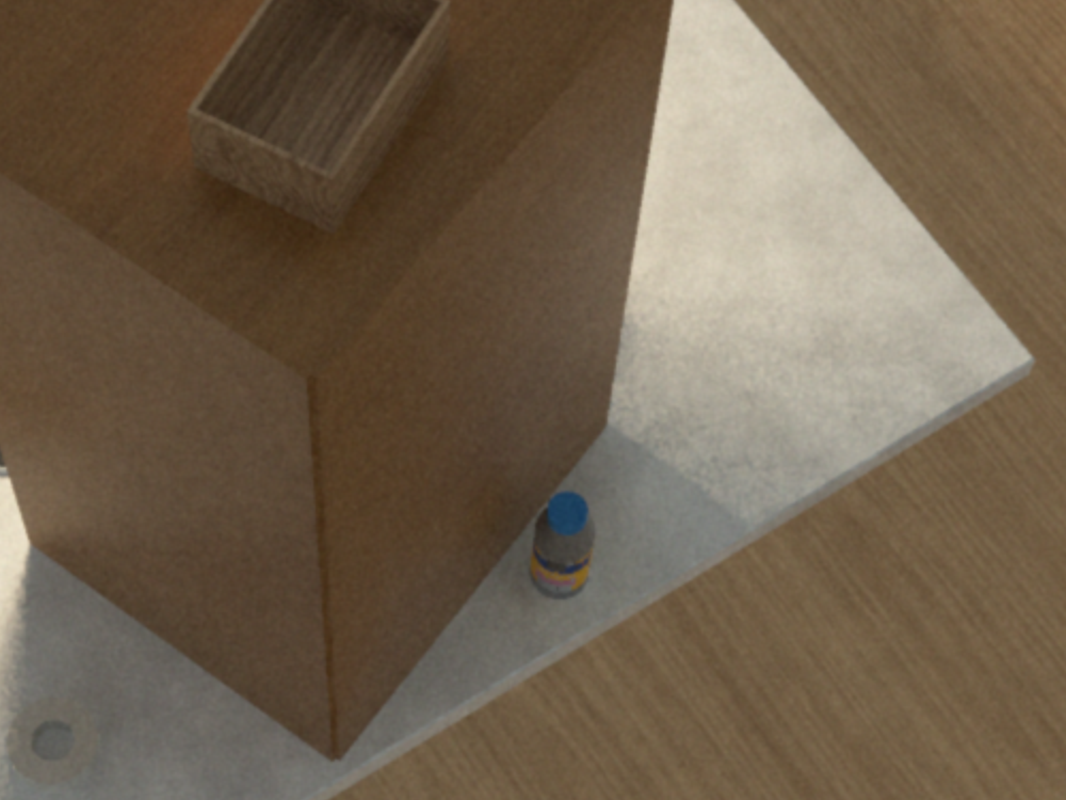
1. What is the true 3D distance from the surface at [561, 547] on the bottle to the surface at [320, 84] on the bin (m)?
roughly 0.56 m
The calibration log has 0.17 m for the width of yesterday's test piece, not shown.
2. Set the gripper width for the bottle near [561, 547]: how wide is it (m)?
It's about 0.04 m across.
